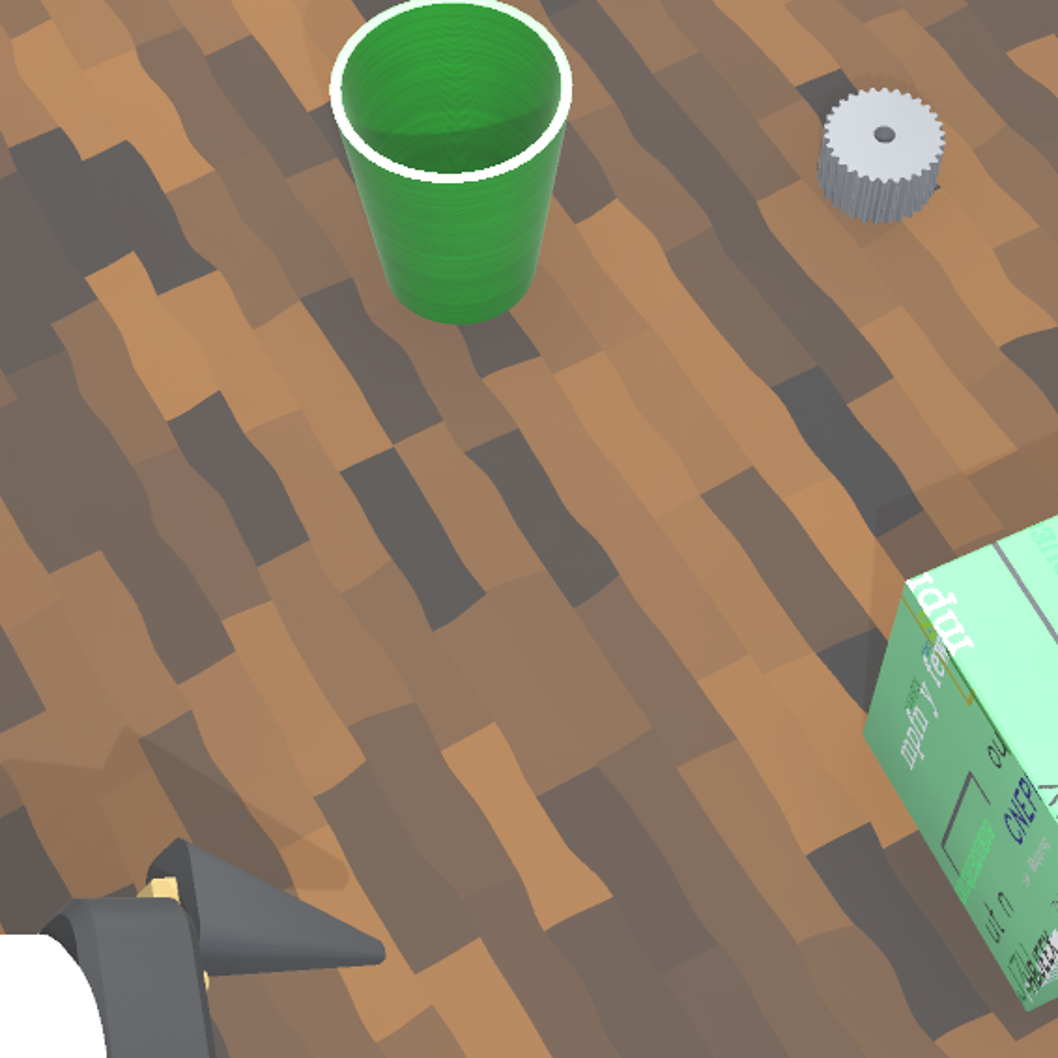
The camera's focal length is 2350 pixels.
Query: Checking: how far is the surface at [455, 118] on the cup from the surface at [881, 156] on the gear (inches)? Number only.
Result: 5.3
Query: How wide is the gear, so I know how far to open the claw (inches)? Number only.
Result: 1.5
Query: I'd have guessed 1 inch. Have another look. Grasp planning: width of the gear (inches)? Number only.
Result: 1.5
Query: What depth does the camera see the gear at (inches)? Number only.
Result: 29
